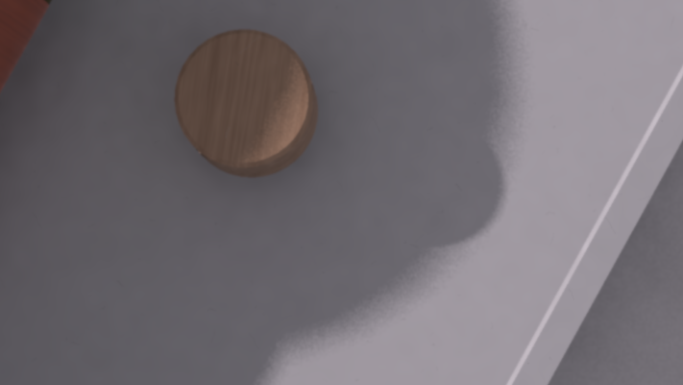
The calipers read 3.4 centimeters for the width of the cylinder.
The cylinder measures 3.4 centimeters across.
